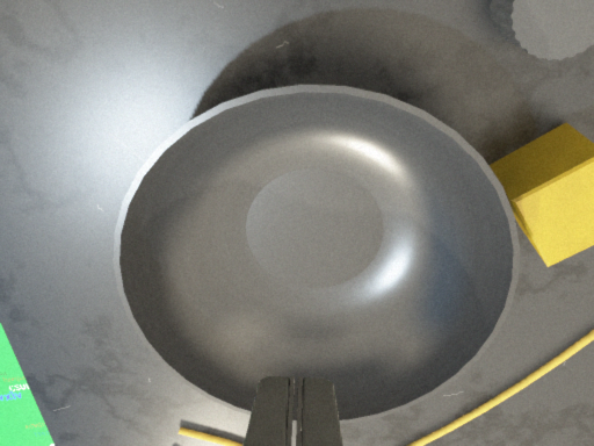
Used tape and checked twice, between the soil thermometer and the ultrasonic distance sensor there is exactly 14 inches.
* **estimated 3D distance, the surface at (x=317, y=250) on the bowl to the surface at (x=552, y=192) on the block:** 5.1 inches
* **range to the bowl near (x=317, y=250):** 12.3 inches
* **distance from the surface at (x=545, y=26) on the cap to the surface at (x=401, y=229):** 4.9 inches
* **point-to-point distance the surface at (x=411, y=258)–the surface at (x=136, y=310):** 6.1 inches
